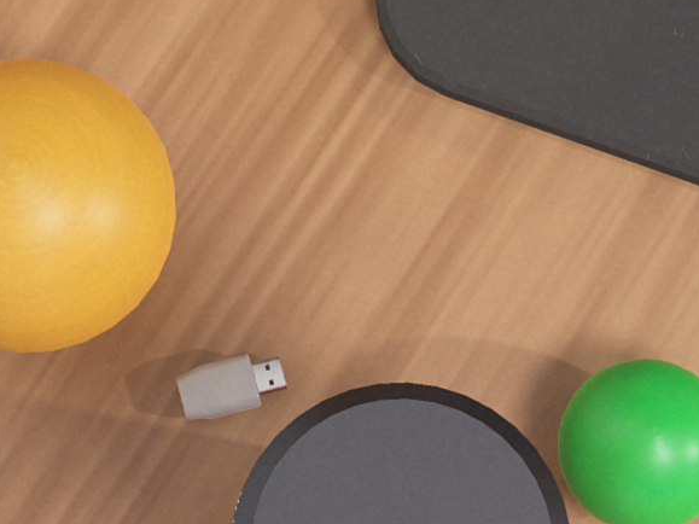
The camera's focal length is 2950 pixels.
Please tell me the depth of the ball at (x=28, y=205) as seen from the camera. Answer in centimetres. 63.5
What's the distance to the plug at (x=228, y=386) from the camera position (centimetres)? 68.6
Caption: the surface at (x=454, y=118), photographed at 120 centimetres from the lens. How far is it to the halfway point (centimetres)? 60
